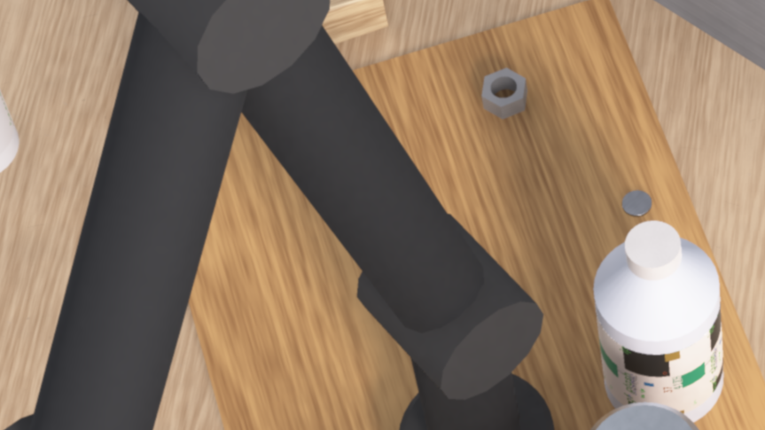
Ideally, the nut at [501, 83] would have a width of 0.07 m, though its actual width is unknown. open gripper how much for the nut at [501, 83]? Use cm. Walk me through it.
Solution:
Depth ≈ 176.5 cm
Endpoints: (483, 102), (526, 84)
Span in pixels = √((526 - 483)² + (102 - 84)²) = 47 px
Focal length ≈ 2870 px
Actual span = depth × span in pixels / focal length = 176.5 × 47 / 2870 = 2.9 cm
